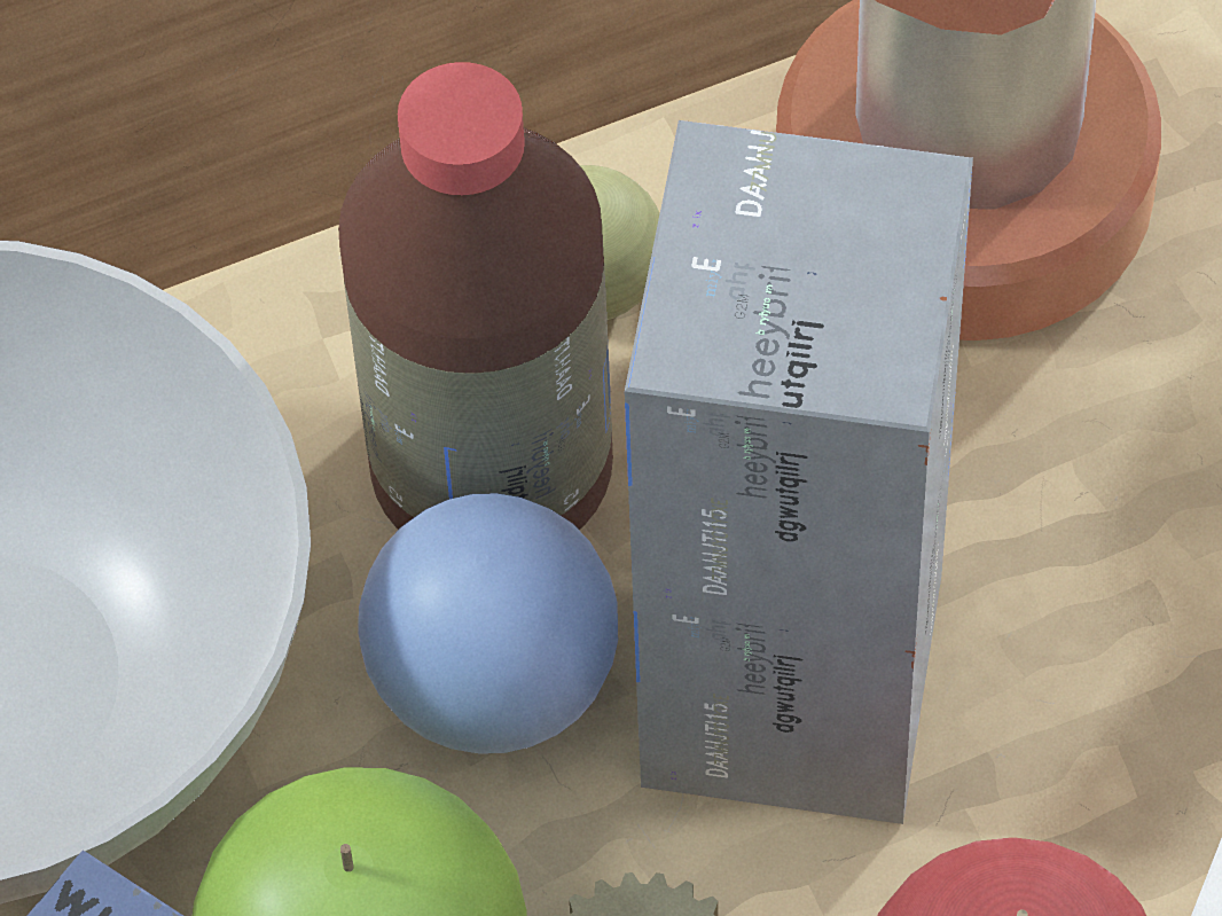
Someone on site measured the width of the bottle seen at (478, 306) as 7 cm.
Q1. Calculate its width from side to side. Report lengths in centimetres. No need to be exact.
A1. You said it's 7 cm.

